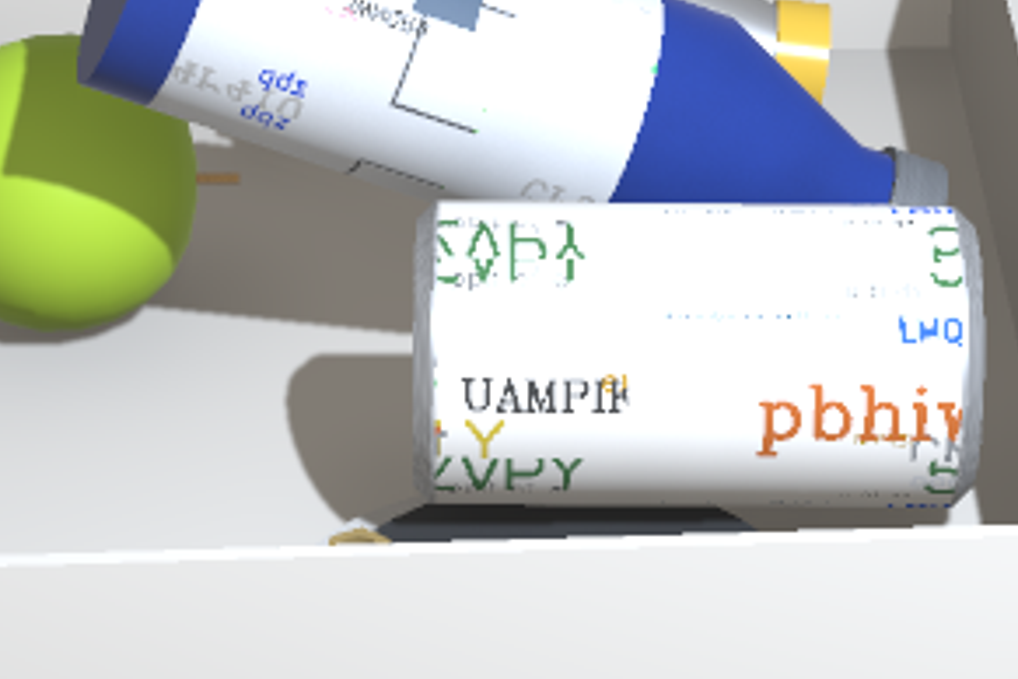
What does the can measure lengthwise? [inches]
About 4.7 in.

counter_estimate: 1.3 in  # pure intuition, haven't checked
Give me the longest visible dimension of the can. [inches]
About 4.7 in.

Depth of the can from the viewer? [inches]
About 41.6 in.

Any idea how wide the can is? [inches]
About 2.6 in.

